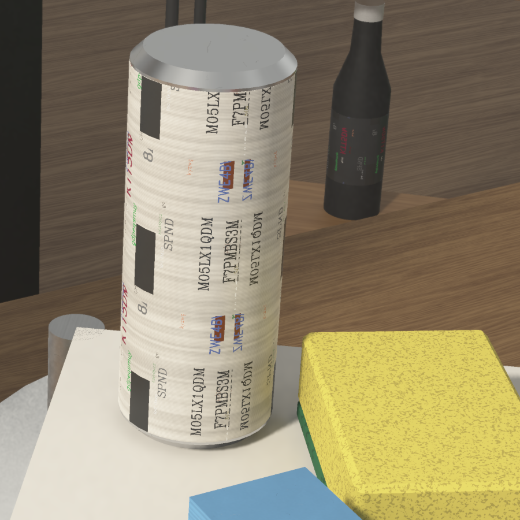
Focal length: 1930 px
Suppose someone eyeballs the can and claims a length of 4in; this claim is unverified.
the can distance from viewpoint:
23.9in.
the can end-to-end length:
5.5in.
